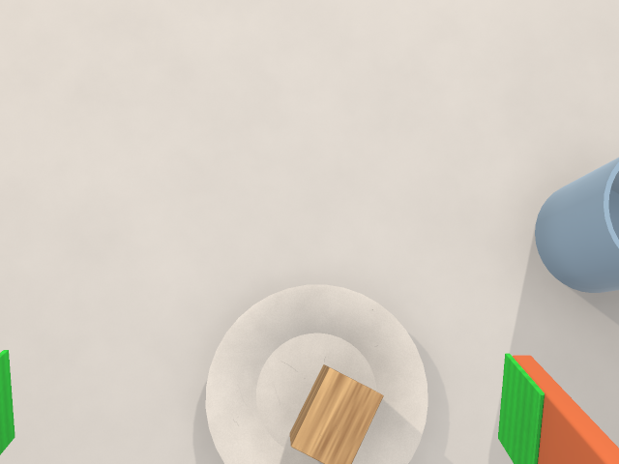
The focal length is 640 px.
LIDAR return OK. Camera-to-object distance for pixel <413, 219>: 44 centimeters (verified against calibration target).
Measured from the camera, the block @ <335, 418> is 36 centimeters away.
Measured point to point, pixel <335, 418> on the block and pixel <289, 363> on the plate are 7 centimeters apart.
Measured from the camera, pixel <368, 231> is 44 centimeters away.
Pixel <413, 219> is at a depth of 44 centimeters.
